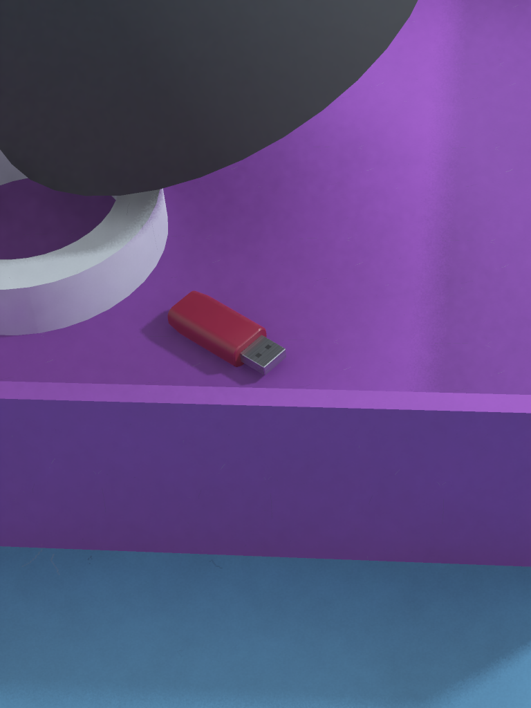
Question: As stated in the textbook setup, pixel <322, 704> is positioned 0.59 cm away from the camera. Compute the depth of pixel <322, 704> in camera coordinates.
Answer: It looks closer to 0.59 meters, so I'd double-check that 0.59 cm.

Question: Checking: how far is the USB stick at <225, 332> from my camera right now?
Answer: That's 0.69 meters.

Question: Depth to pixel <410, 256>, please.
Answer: The camera is 0.725 meters from pixel <410, 256>.

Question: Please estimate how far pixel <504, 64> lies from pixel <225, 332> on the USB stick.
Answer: It comes to 0.199 meters.

